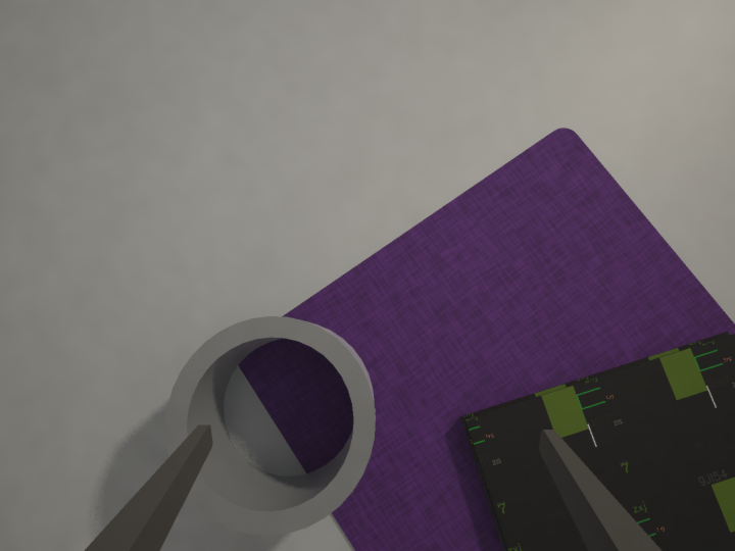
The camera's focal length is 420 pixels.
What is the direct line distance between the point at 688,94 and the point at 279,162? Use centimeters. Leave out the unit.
26
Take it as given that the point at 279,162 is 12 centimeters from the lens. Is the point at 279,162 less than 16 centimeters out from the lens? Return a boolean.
true
